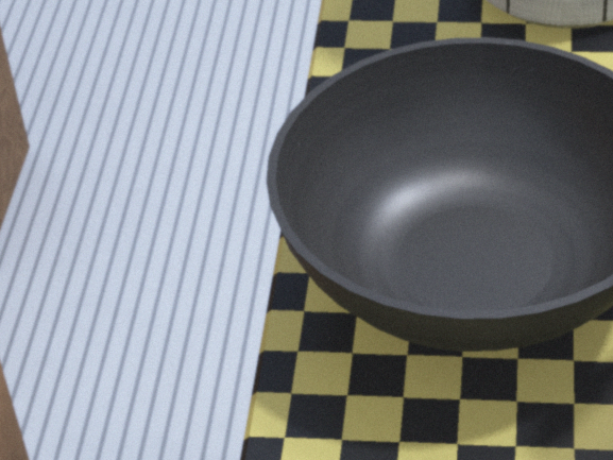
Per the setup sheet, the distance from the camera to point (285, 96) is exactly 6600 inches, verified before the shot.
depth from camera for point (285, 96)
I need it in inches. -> I think there's been a mix-up: it looks like 80.8 inches, not 6600 inches.
